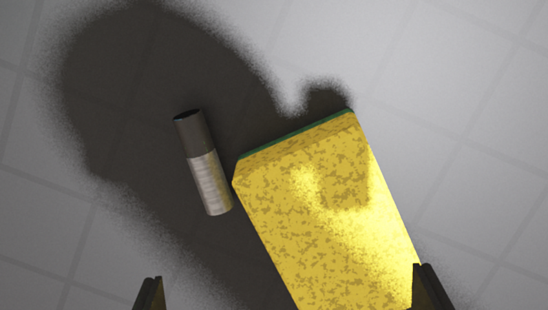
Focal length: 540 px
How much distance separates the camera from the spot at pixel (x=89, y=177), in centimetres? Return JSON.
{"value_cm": 26.6}
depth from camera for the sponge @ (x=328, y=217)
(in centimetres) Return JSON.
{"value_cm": 23.5}
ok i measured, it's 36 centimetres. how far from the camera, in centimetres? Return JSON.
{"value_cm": 36}
